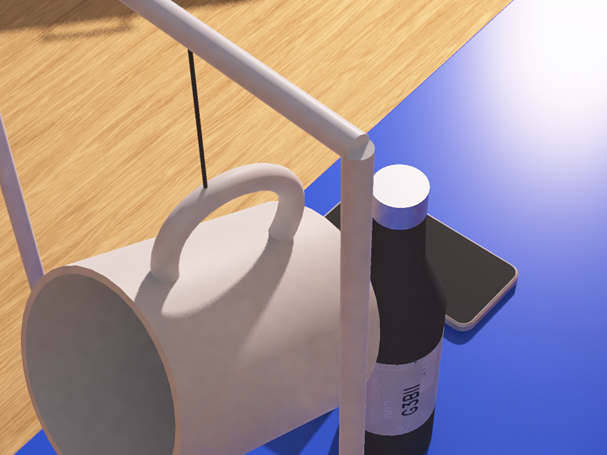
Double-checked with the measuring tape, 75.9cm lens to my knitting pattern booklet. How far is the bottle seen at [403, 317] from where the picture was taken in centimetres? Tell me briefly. Relative to the camera, the bottle seen at [403, 317] sits at a depth of 68.8cm.
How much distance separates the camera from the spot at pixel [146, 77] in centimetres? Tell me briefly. In camera coordinates, the spot at pixel [146, 77] has a depth of 233.7cm.
